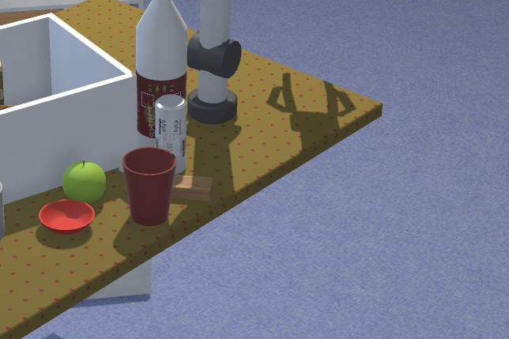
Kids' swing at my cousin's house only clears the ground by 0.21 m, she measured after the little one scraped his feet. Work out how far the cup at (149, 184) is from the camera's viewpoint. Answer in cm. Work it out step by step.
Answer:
Physical size ≈ 7.4 cm
Endpoints: (126, 186), (172, 186)
Apparent size = 172 - 126 = 46 px
Focal length ≈ 1350 px
Distance from the camera = focal length * physical size / apparent size = 1350 * 7.4 / 46 = 217.2 cm
